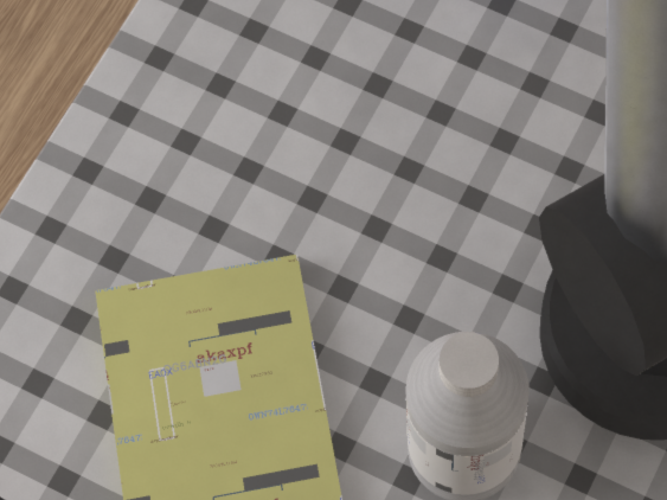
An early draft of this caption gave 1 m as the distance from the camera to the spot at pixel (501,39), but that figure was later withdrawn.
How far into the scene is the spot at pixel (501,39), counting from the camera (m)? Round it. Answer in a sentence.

The camera is separated from the spot at pixel (501,39) by 1.21 m.

